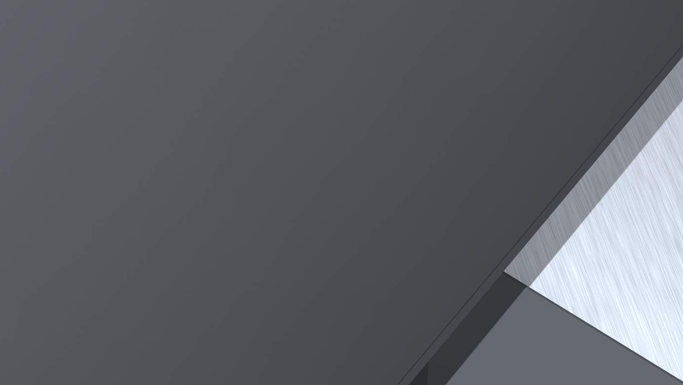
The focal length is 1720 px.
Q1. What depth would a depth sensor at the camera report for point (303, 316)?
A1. 44 centimetres

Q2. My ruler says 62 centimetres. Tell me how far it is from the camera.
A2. 62 centimetres

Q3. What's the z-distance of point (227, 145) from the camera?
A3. 50 centimetres

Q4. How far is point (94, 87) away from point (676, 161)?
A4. 65 centimetres

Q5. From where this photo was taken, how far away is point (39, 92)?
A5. 40 centimetres

